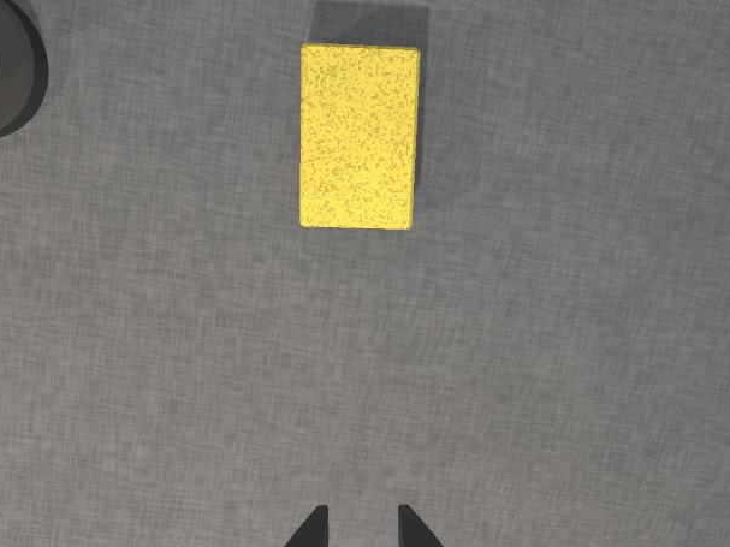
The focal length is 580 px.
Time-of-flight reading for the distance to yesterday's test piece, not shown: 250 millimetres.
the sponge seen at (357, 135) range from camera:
332 millimetres
